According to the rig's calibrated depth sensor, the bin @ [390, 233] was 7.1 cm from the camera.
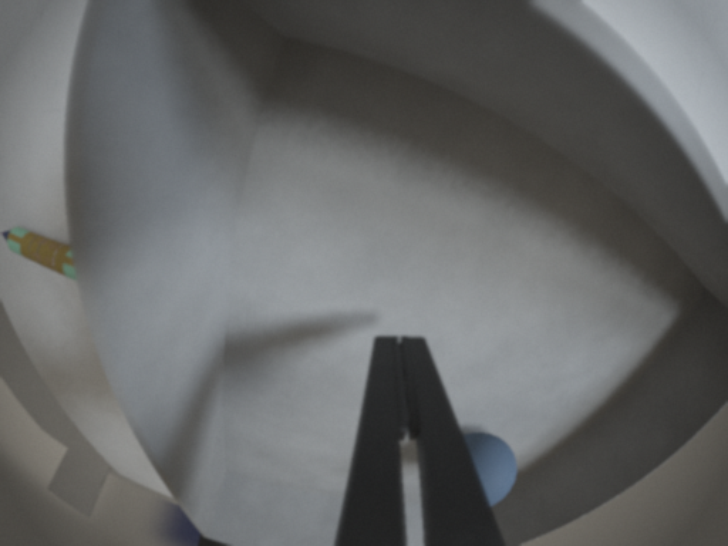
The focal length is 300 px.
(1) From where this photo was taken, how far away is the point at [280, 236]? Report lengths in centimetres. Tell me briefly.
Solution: Depth: 7.2 cm.
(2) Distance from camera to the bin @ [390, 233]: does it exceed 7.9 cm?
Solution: No.
